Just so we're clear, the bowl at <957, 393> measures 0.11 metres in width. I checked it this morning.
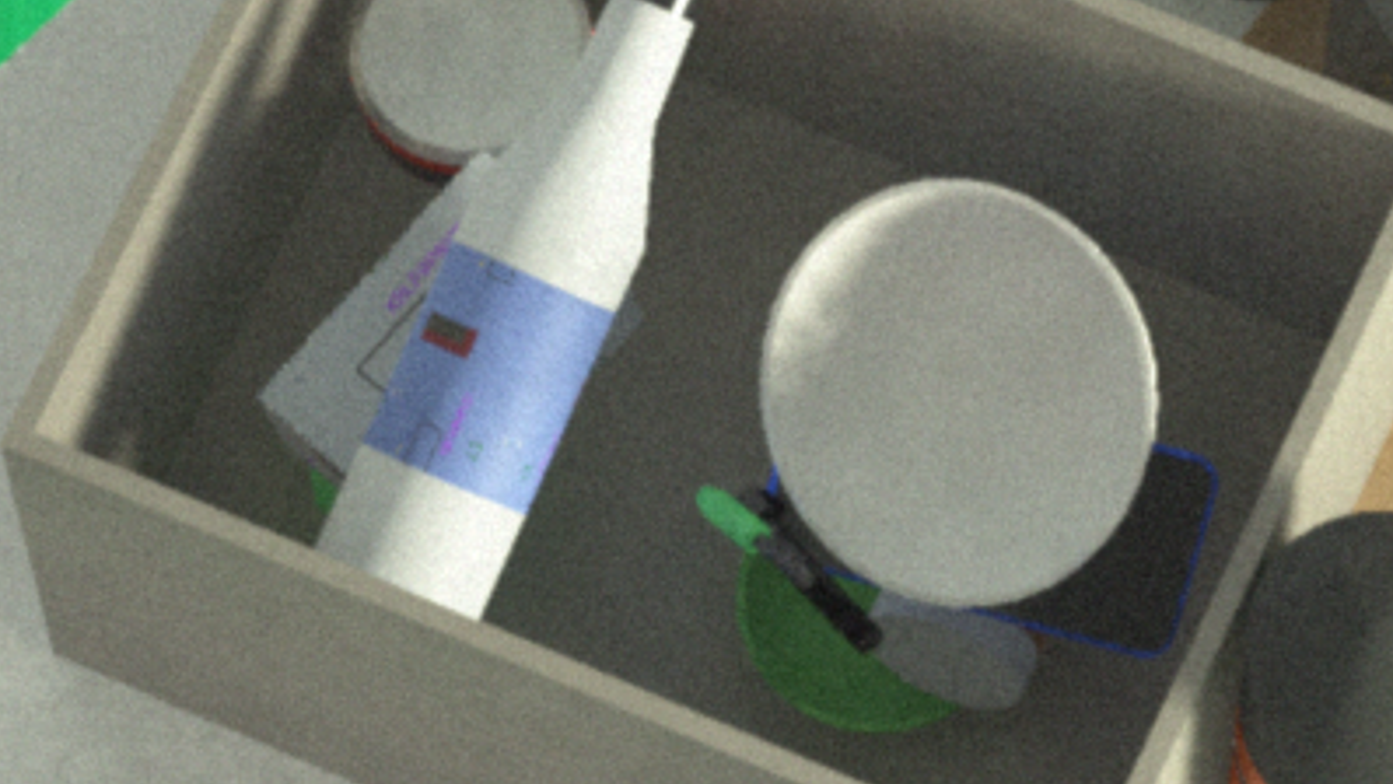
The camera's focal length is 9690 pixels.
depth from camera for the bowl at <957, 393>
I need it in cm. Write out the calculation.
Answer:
Real size = 11.0 cm (from the question)
Opposite edges: (761, 392), (1153, 392)
Size in the image = 1153 − 761 = 392 px
Depth = focal length × real size / size in the image = 9690 × 11.0 / 392 = 271.9 cm
